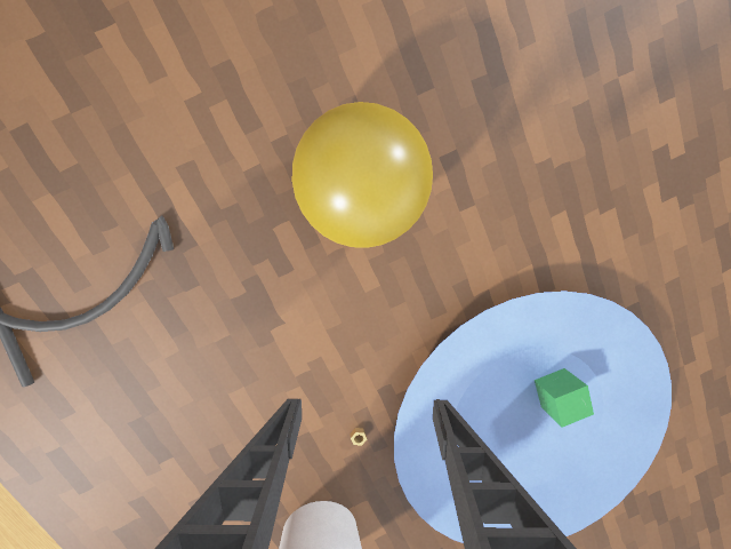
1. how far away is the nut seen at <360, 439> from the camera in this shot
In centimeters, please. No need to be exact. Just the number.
25
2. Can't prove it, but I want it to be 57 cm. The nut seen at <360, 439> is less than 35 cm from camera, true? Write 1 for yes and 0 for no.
1
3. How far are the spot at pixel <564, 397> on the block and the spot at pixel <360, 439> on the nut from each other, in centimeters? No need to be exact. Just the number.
13
